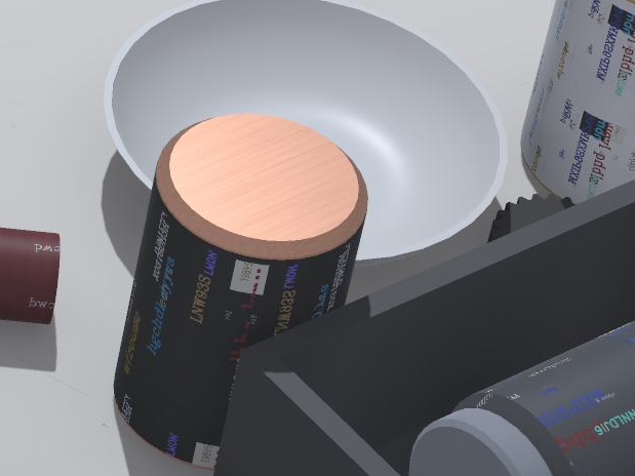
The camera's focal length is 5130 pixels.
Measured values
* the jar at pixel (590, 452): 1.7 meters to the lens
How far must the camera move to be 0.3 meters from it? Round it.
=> 1.4 meters
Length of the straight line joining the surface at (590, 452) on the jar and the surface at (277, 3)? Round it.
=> 0.3 meters
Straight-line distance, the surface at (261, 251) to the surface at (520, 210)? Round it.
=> 0.2 meters
